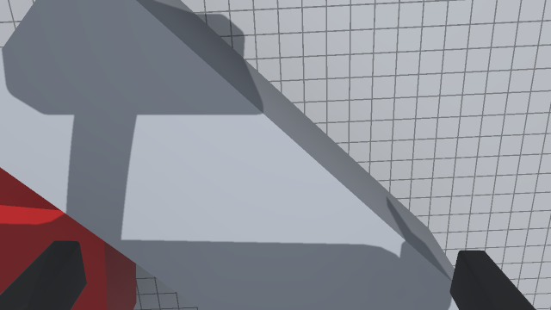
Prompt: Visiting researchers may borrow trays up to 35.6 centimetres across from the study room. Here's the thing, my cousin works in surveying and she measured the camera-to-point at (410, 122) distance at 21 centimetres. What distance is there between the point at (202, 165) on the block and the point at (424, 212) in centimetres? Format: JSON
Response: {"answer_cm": 12.9}

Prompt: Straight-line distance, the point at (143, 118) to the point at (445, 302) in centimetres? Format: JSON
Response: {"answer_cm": 13.6}

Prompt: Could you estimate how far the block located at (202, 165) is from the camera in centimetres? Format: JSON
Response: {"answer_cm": 15.4}

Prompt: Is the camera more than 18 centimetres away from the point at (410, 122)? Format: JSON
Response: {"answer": true}

